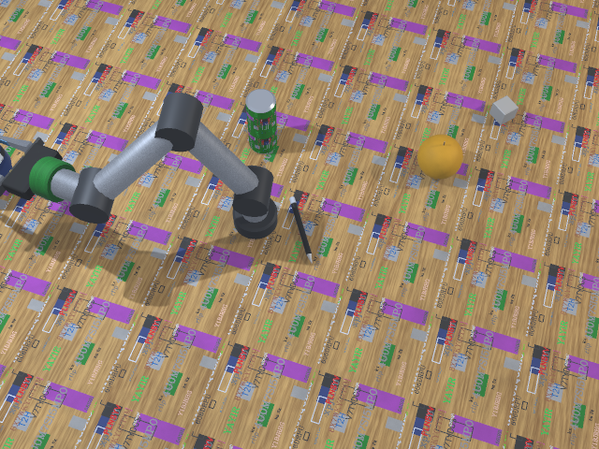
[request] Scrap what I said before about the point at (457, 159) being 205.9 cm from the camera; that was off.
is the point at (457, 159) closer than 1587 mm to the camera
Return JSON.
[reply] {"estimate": true}
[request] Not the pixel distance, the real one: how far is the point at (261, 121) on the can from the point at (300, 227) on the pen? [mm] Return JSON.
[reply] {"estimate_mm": 200}
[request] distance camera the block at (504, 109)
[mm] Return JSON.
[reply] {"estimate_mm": 1433}
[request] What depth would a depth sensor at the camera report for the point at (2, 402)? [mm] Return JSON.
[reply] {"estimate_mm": 1192}
